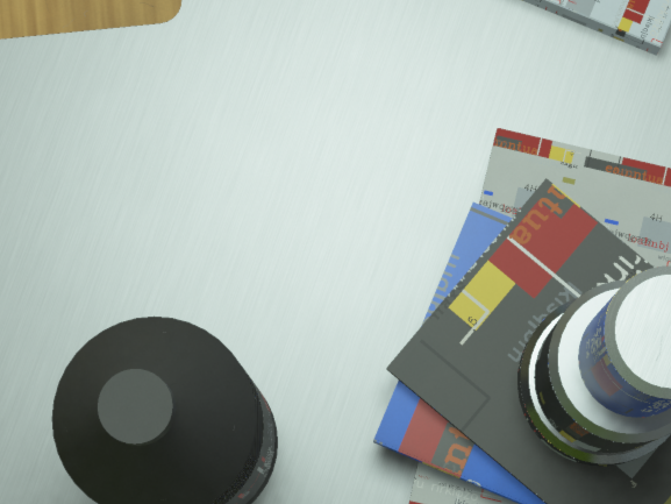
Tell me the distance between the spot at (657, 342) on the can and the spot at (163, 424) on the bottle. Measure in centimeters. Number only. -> 19.9
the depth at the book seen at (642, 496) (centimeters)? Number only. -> 121.1
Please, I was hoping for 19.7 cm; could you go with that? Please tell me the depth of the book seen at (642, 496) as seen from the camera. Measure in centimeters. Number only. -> 121.1
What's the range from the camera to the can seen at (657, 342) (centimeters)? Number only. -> 94.1
